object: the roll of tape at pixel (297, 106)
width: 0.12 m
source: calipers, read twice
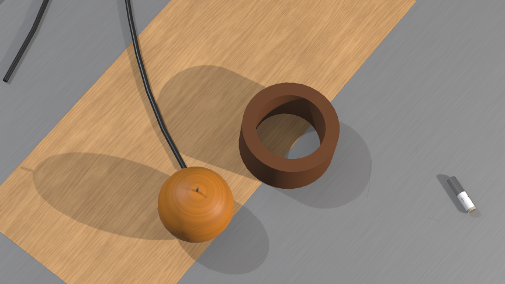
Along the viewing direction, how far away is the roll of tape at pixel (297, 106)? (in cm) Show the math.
Actual size = 12.0 cm (your figure)
Edges: (241, 127), (336, 144)
Apparent size = √((336 - 241)² + (144 - 127)²) = 97 px
Focal length ≈ 1580 px
Distance = focal length · actual size / apparent size = 1580 · 12.0 / 97 = 195.5 cm
